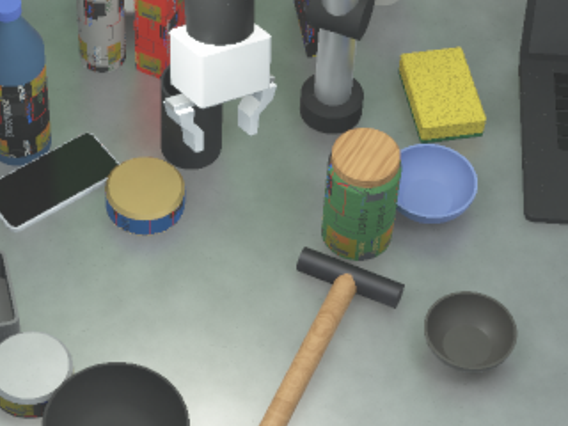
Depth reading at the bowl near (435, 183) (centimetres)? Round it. 207
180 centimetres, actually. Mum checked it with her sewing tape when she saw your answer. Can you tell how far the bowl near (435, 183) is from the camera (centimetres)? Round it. 180
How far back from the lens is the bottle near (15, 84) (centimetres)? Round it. 170
